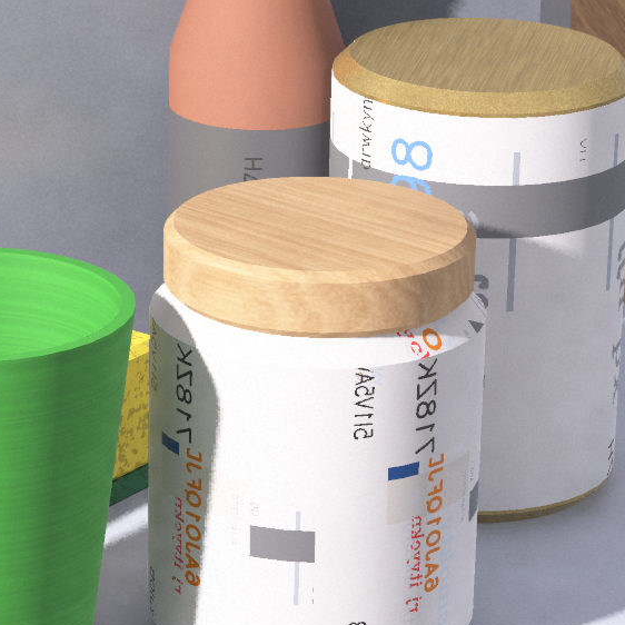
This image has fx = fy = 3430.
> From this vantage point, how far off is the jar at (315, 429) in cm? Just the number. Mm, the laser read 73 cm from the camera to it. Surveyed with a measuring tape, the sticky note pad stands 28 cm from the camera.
73
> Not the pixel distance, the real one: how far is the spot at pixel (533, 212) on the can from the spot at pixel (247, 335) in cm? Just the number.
11
